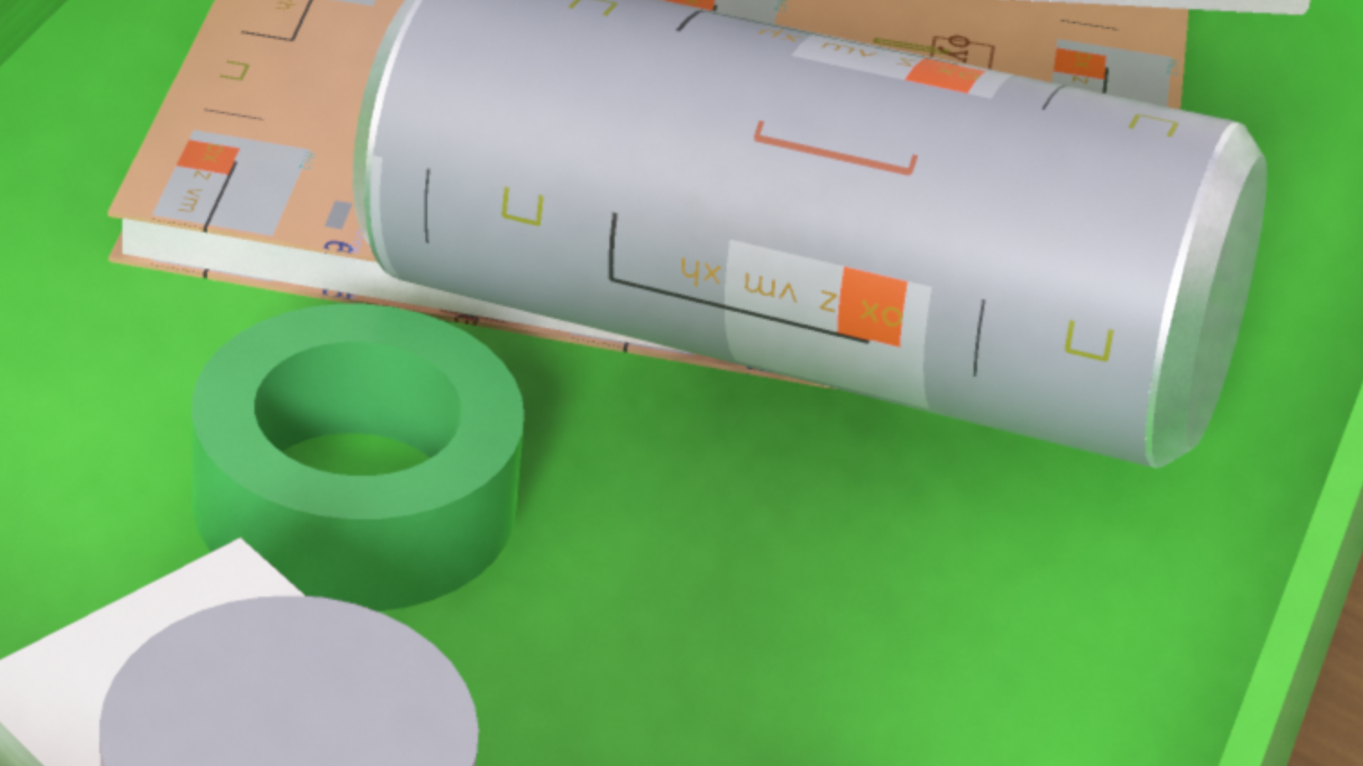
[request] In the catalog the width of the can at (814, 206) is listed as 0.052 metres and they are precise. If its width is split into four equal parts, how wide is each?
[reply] Going by the figure you gave, it's 0.013 metres.
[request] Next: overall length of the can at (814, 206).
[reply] 0.138 metres.
